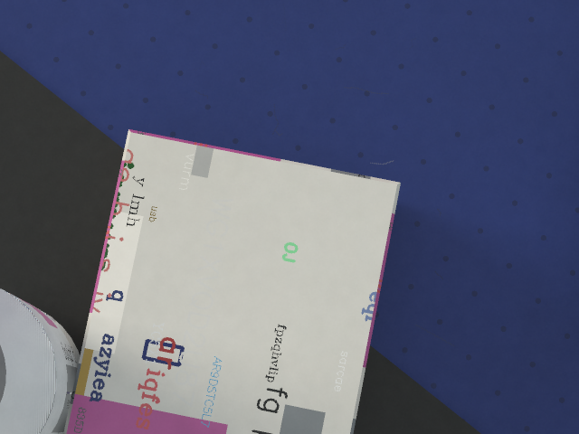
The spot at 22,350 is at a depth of 0.321m.
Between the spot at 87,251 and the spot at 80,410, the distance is 0.05m.
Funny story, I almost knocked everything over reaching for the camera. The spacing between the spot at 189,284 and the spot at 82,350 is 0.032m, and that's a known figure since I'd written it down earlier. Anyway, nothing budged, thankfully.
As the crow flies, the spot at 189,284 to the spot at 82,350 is 0.032m.
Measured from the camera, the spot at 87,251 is 0.423m away.
